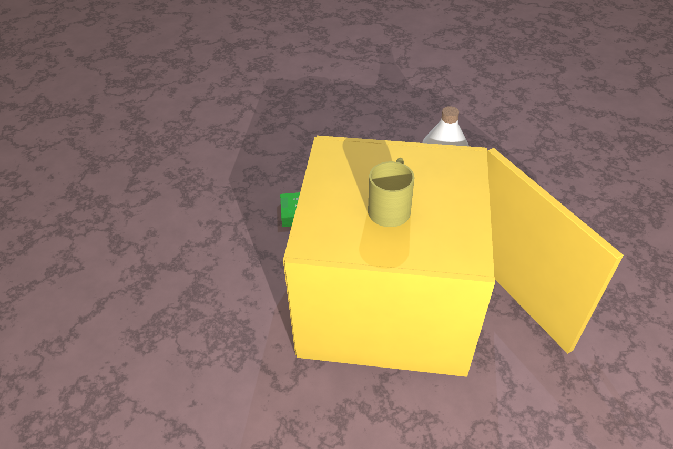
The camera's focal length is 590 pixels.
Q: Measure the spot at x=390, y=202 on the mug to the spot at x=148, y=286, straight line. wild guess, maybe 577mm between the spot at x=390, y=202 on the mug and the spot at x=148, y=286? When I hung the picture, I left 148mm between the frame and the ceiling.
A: 579mm
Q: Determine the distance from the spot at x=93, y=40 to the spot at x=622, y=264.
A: 1642mm
